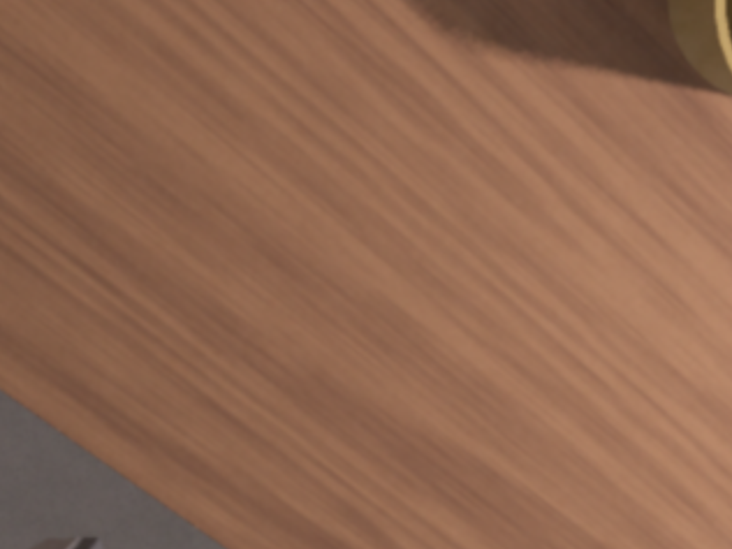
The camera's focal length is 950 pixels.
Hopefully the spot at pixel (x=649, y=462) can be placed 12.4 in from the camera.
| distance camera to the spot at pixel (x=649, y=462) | 17.3 in |
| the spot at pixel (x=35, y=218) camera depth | 17.2 in |
